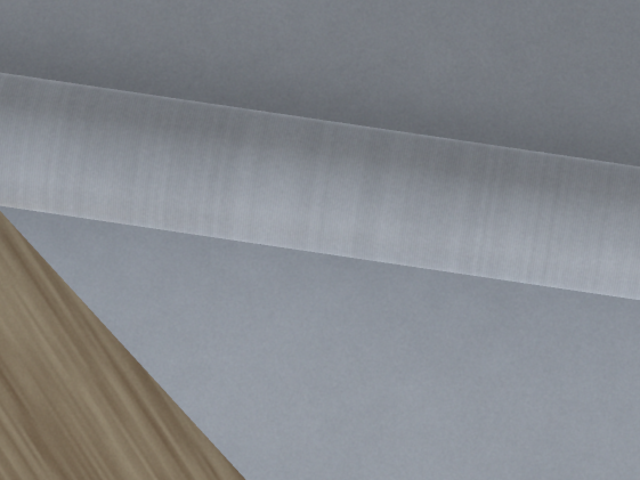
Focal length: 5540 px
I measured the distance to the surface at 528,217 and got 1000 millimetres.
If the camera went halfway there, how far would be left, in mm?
500
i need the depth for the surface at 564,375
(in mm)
1022
